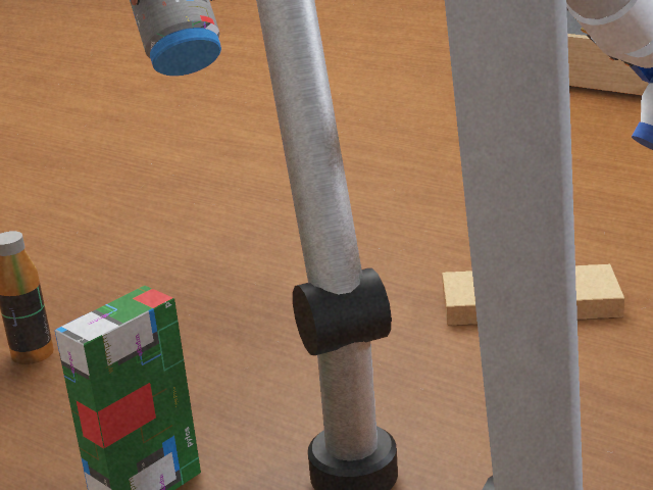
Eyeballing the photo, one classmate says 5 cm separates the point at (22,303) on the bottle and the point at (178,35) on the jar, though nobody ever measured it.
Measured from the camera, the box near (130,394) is 89 cm away.
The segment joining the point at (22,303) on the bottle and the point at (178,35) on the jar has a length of 32 cm.
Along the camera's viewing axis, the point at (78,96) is 197 cm out.
